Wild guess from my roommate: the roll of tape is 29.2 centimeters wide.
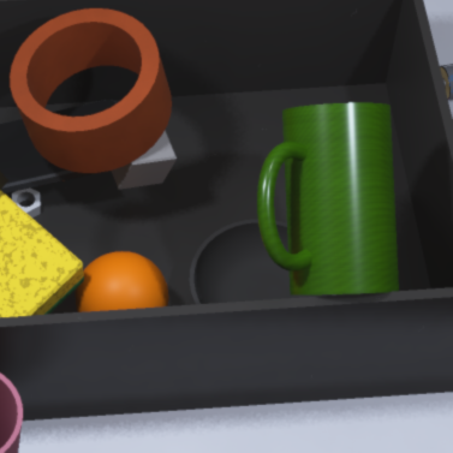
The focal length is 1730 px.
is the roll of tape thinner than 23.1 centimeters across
yes
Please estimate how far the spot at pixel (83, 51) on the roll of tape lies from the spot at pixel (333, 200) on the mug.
Estimated: 22.5 centimeters.
